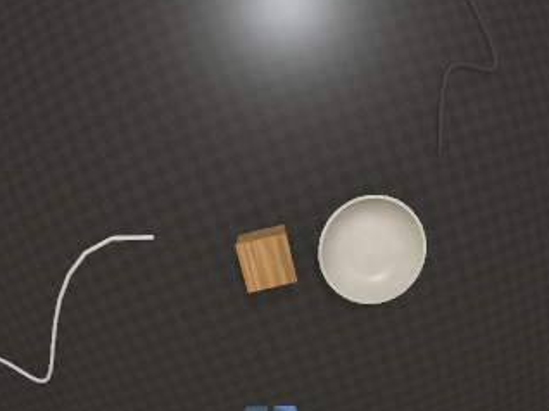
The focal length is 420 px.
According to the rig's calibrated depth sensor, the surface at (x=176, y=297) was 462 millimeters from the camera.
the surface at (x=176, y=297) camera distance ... 462 millimeters
